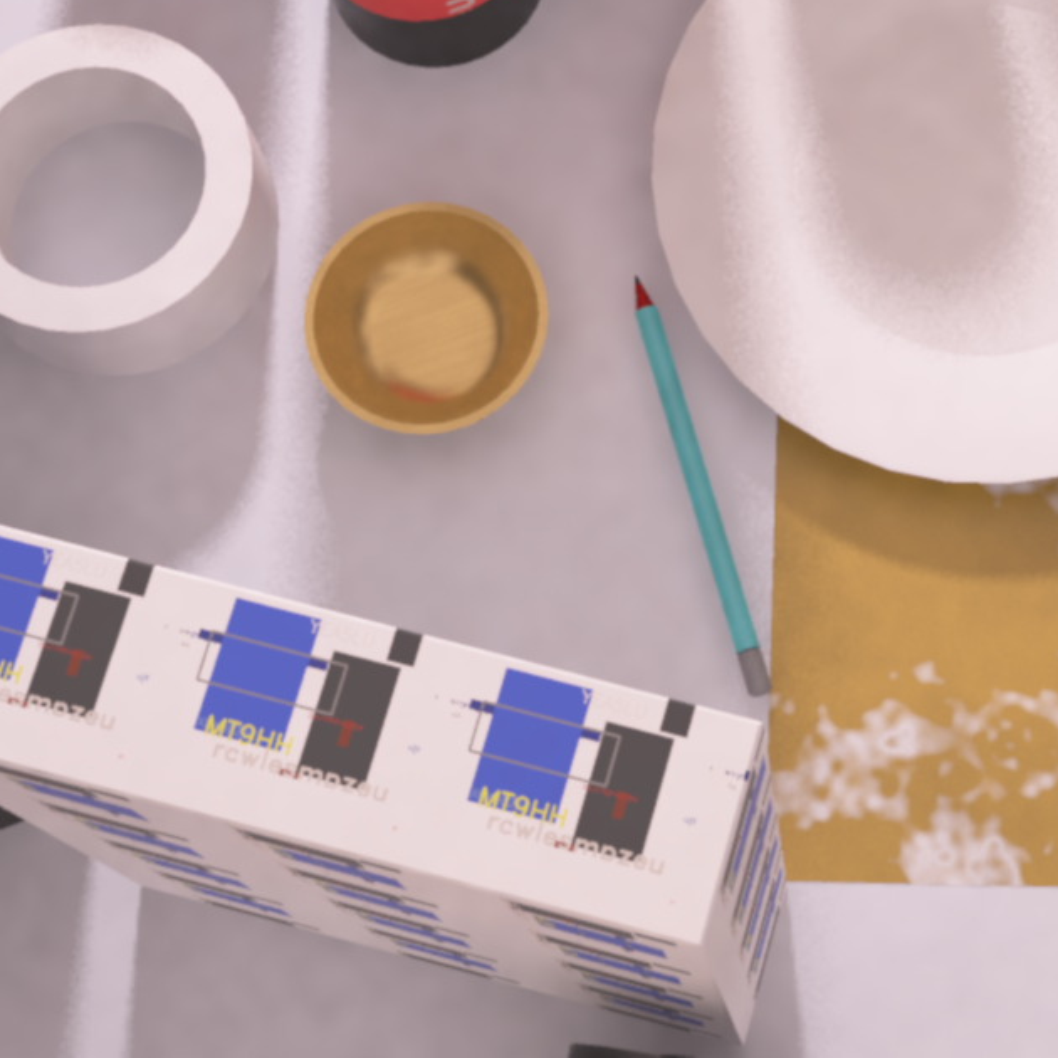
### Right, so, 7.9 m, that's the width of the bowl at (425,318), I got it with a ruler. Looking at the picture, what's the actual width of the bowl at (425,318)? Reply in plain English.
7.9 m can't be right. It looks like about 7.9 cm.

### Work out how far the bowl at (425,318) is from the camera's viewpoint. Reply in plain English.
It's roughly 99.5 cm from the lens.

